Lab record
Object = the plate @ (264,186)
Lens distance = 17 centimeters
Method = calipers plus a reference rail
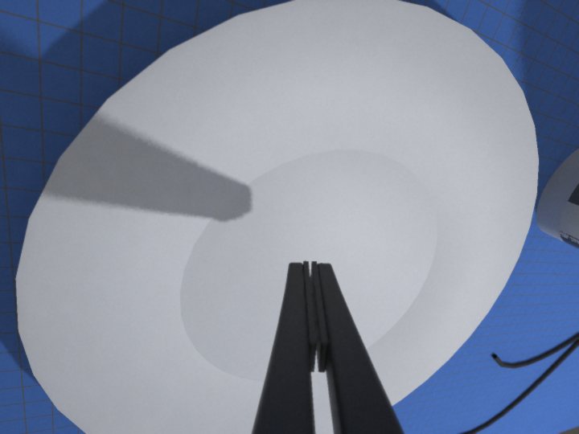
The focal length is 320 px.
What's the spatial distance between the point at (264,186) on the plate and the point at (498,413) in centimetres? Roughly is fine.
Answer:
52 centimeters
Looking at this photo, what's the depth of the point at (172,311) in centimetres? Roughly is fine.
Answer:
18 centimeters
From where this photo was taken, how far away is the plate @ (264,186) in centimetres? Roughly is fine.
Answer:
17 centimeters
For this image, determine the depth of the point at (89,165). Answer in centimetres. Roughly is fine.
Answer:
12 centimeters
